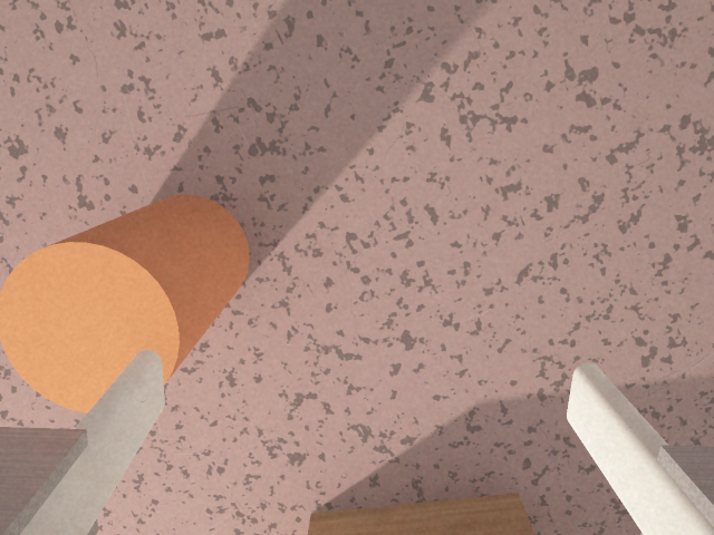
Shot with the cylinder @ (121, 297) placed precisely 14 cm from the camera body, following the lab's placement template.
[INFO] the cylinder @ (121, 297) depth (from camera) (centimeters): 14
